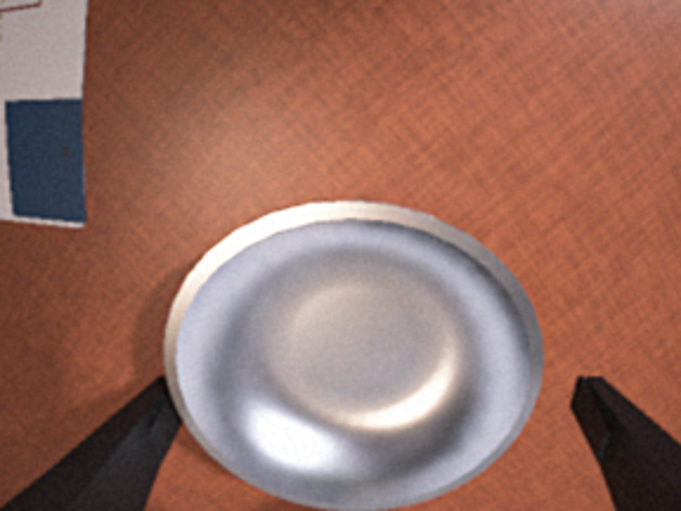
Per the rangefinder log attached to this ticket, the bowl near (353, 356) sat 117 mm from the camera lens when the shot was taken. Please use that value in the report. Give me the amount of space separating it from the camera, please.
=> 117 mm.
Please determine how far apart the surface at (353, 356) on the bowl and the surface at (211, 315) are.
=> 37 mm.
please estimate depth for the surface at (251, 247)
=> 95 mm.
